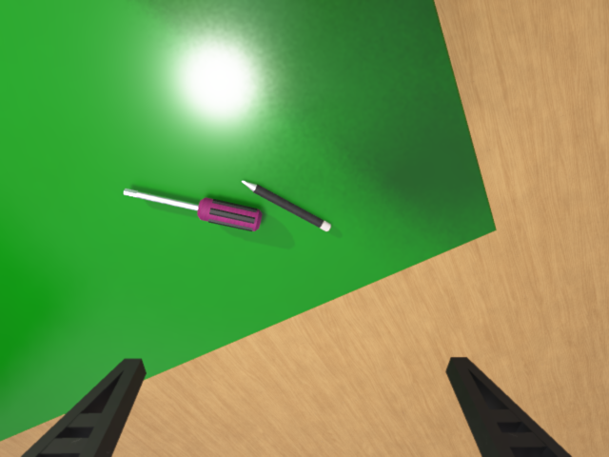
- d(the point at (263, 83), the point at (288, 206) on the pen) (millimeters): 96
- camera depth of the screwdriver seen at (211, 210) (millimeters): 266
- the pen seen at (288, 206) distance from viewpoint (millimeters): 280
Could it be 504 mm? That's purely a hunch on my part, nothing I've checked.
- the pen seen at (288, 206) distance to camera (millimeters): 280
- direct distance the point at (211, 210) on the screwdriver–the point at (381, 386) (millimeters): 1616
